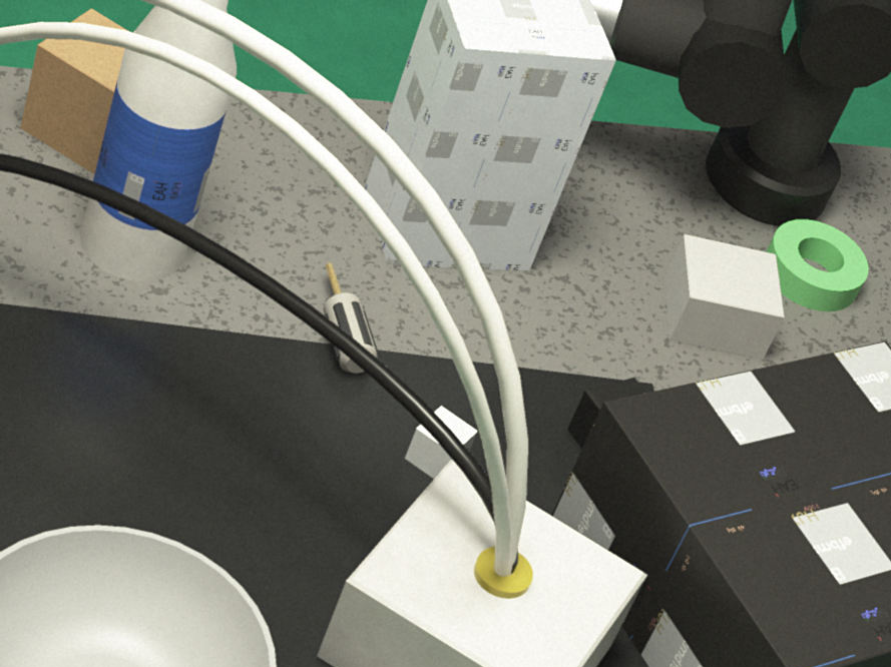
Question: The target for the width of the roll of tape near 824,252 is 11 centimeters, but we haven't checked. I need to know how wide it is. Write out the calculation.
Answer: Depth ≈ 156.4 cm
Opposite edges: (771, 243), (860, 288)
Size in pixels = sqrt((860 - 771)^2 + (288 - 243)^2) = 100 px
Focal length ≈ 2450 px
True size = depth * size in pixels / focal length = 156.4 * 100 / 2450 = 6.4 cm
